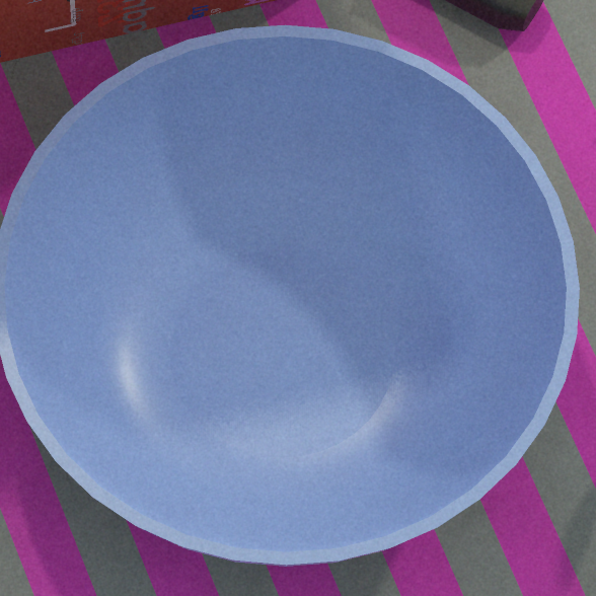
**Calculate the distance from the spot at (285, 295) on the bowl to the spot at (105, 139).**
That's roughly 0.058 m.

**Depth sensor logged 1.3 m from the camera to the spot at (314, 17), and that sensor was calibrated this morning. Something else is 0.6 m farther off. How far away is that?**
That comes to 1.9 m.

